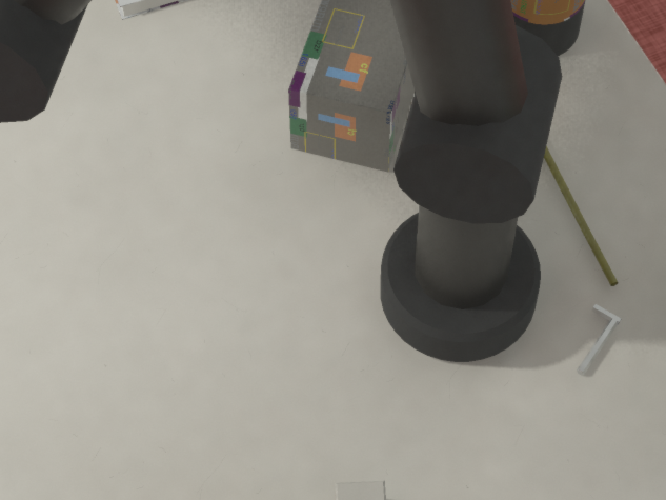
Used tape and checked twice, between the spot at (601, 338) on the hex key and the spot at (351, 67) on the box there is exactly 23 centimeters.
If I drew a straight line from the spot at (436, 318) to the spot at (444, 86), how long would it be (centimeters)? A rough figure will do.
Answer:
Around 23 centimeters
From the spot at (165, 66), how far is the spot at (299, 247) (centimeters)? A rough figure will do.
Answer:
Around 17 centimeters
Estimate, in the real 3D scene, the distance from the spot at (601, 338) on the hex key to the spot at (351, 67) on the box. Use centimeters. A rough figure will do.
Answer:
23 centimeters
